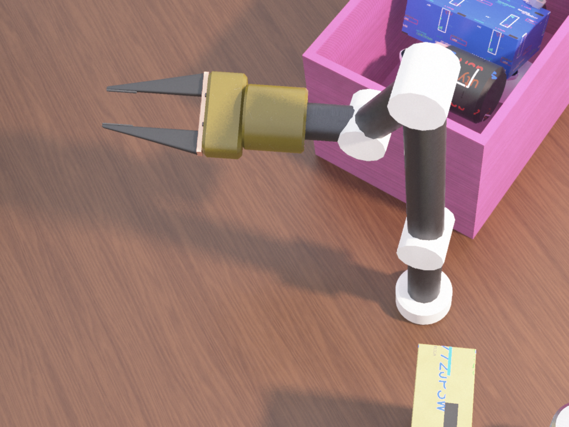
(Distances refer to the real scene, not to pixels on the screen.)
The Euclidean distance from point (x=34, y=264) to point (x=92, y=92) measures 0.31 m.
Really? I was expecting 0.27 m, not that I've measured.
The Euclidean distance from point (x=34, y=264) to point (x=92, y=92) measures 0.31 m.
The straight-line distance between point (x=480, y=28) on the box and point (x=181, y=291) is 0.53 m.
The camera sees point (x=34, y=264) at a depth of 1.38 m.
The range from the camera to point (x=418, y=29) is 1.34 m.
